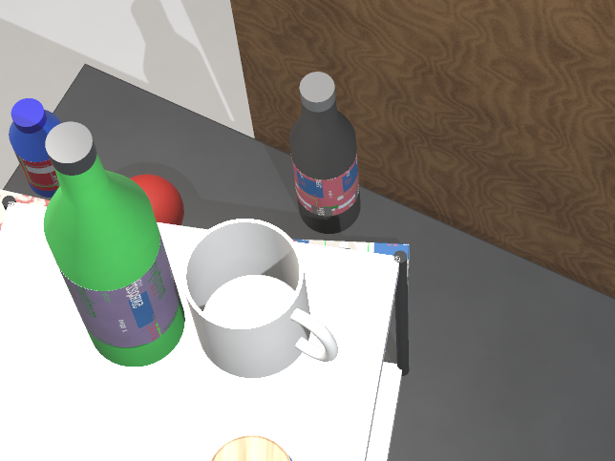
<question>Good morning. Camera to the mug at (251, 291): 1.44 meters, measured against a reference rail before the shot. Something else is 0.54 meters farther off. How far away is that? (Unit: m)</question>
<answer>1.98</answer>
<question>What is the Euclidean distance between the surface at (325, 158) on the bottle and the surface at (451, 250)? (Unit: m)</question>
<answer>0.19</answer>
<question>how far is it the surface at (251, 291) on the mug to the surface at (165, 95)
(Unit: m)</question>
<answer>1.29</answer>
